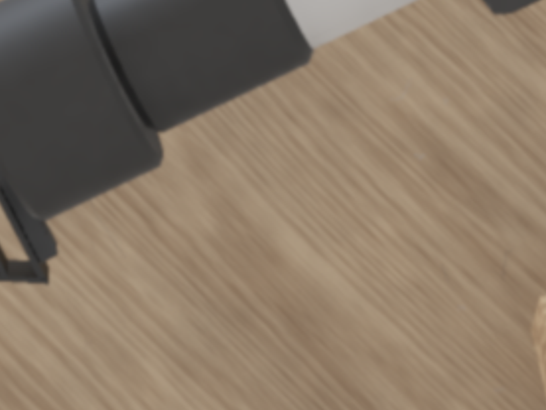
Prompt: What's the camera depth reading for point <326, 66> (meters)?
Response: Point <326, 66> sits about 1.356m away.

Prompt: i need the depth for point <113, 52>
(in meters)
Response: Looks like 1.177m.

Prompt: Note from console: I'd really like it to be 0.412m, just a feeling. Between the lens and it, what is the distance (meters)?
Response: Point <113, 52> sits about 1.177m away.

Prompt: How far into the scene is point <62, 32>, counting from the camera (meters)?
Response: The depth is 1.172m.

